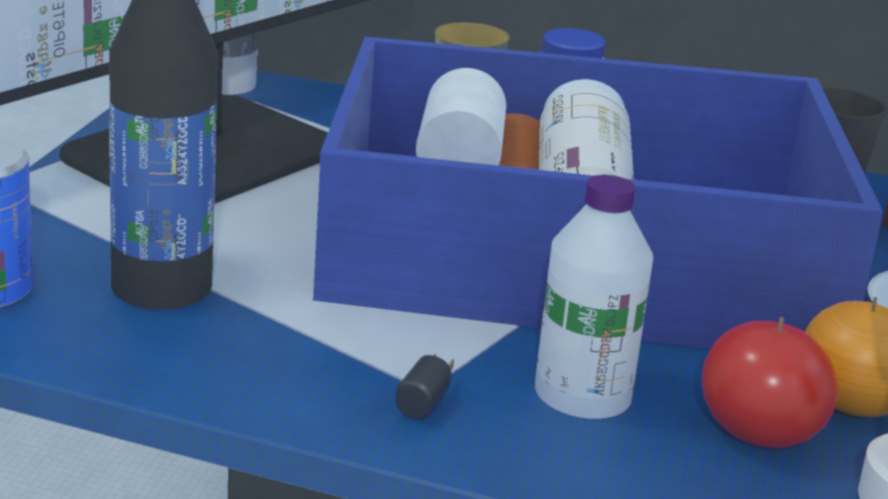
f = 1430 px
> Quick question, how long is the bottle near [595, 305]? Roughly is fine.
16 cm.
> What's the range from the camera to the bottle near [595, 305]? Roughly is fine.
90 cm.
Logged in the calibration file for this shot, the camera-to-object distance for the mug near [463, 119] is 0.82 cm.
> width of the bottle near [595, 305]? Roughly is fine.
6 cm.
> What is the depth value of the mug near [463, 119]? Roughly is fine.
It looks closer to 109 cm, so I'd double-check that 0.82 cm.
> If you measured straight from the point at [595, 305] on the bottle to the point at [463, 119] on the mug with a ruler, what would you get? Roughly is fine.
23 cm.
